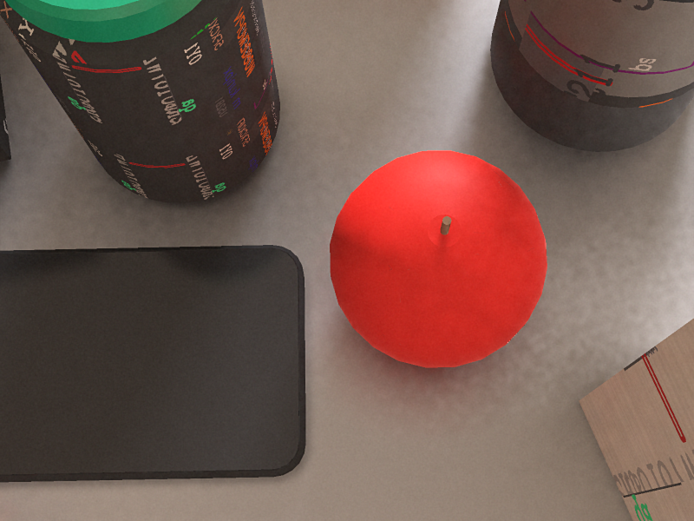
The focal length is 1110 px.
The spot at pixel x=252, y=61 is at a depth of 322 millimeters.
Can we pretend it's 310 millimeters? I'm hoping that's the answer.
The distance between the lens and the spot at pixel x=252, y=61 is 322 millimeters.
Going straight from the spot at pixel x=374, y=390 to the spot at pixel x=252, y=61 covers 119 millimeters.
